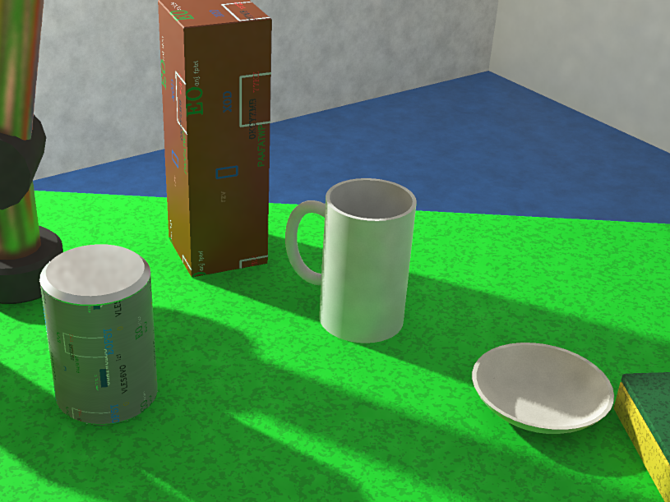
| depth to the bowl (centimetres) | 74.1 |
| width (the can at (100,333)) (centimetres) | 7.2 |
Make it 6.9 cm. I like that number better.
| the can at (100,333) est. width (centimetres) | 7.2 |
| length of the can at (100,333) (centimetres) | 12.6 |
